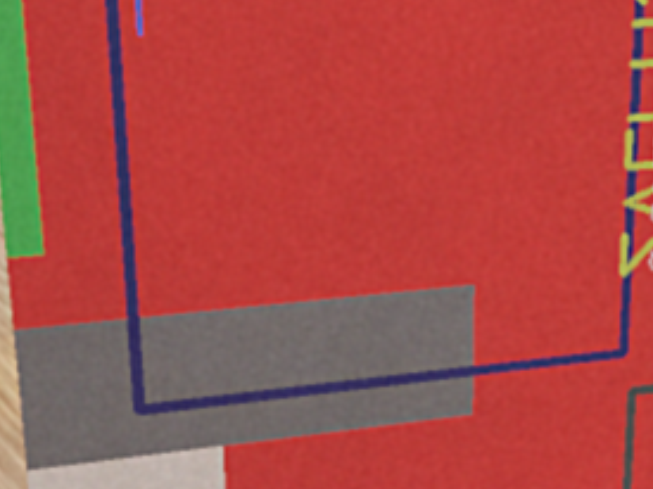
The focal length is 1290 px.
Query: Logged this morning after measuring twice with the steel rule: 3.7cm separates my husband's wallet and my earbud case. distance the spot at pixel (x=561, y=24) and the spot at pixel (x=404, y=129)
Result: Approx. 2.5cm
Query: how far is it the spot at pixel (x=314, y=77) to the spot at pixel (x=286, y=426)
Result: Approx. 4.8cm
